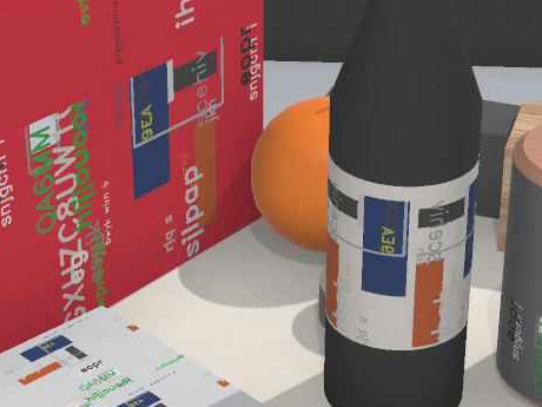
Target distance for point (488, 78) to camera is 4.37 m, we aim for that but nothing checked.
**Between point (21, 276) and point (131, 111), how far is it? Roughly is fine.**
0.09 m

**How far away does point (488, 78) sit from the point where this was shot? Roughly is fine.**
3.22 m

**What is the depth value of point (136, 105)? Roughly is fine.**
0.74 m

